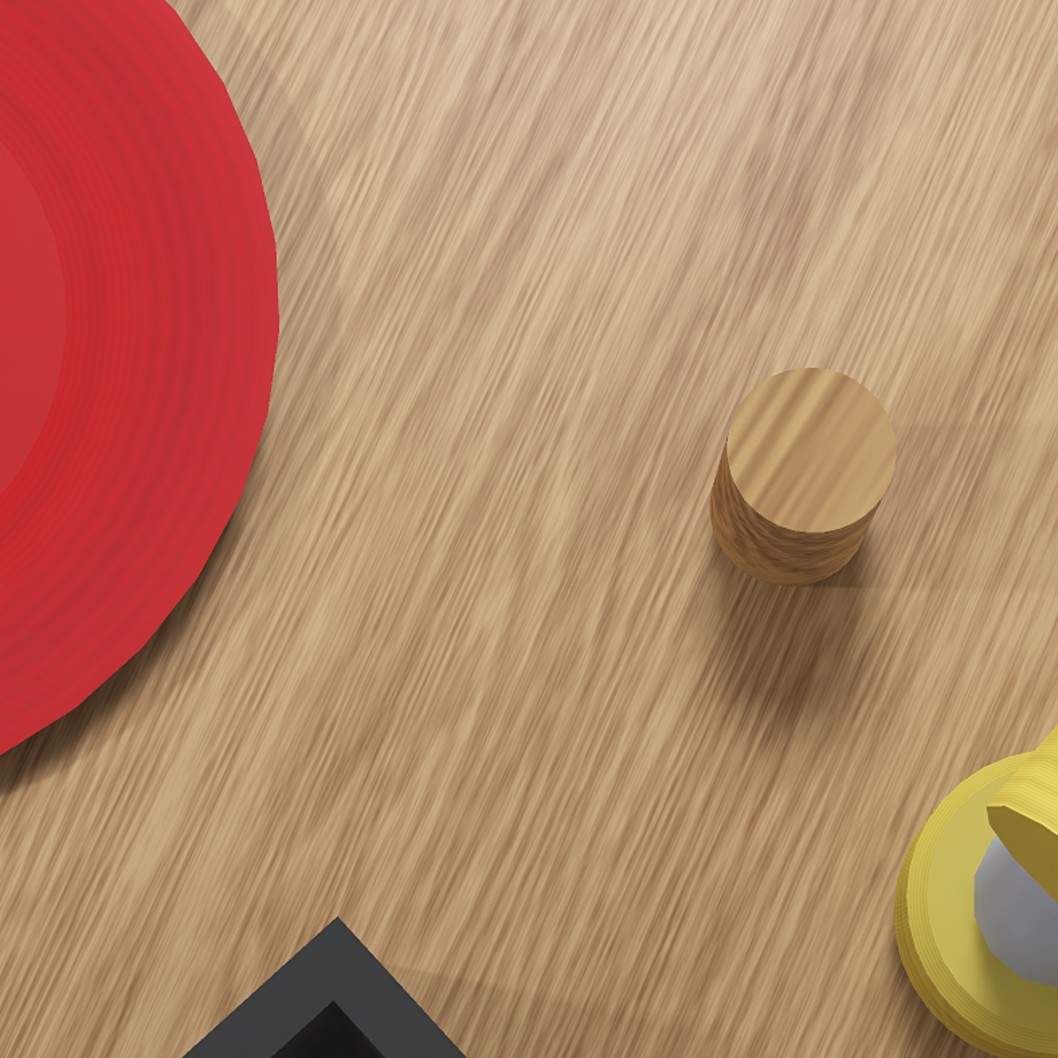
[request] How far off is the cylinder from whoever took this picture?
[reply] Around 0.916 m
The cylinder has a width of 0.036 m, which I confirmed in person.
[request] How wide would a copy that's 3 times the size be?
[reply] 0.108 m
